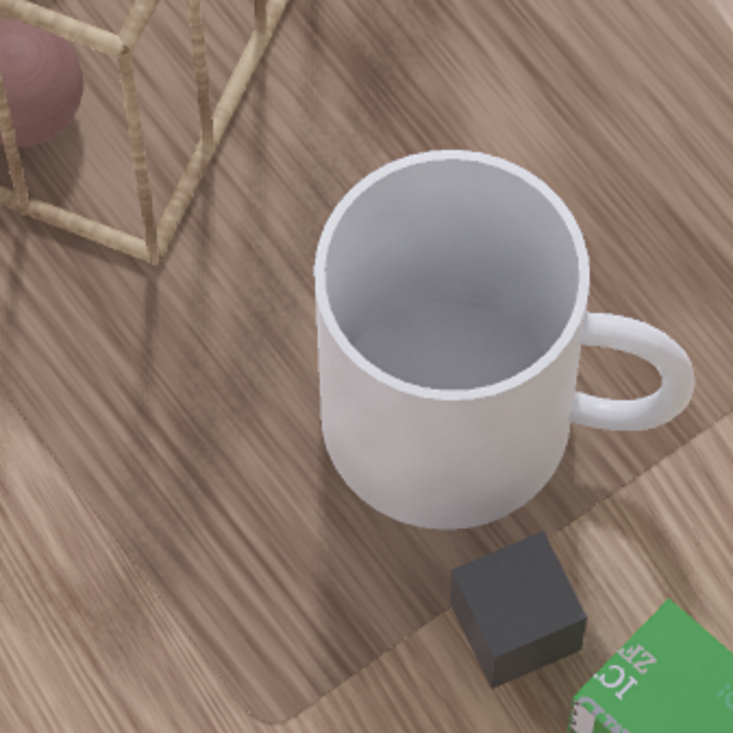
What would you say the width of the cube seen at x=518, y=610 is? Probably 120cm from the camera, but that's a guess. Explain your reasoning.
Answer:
Distance ≈ 105.3 cm
Edges: (467, 633), (569, 584)
Apparent size = √((569 - 467)² + (633 - 584)²) = 113 px
Focal length ≈ 3360 px
True size = distance × apparent size / focal length = 105.3 × 113 / 3360 = 3.5 cm
